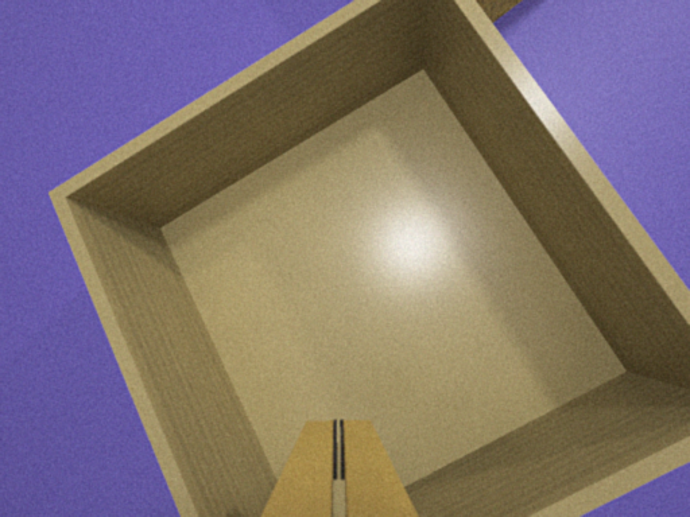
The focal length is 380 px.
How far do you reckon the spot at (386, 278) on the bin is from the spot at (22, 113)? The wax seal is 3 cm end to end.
Roughly 20 cm.
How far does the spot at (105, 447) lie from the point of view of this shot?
Roughly 16 cm.
